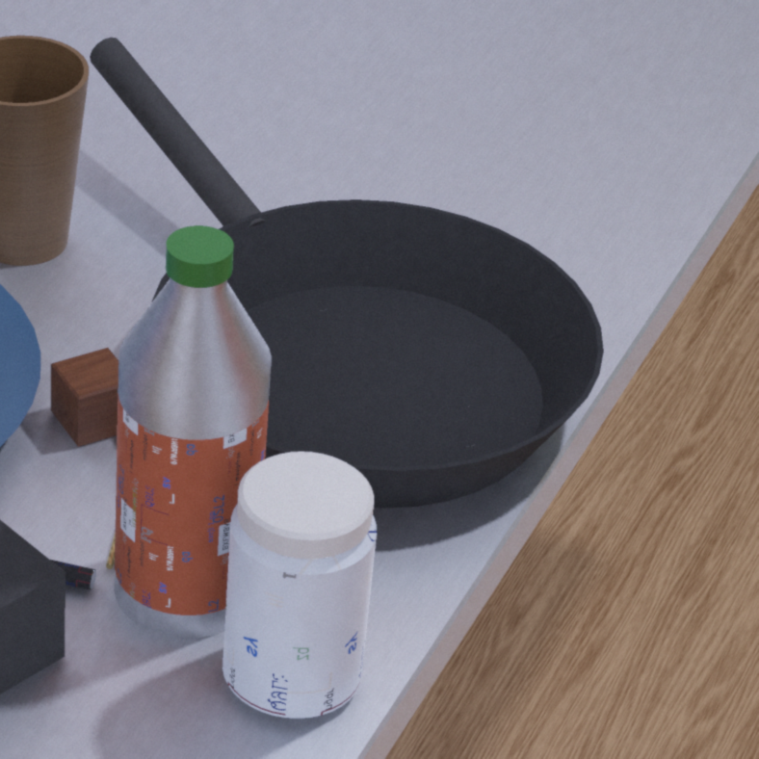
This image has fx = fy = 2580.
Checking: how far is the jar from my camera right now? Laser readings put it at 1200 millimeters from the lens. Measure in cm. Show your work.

Depth ≈ 120.0 cm (given)
Answer: 120.0 cm
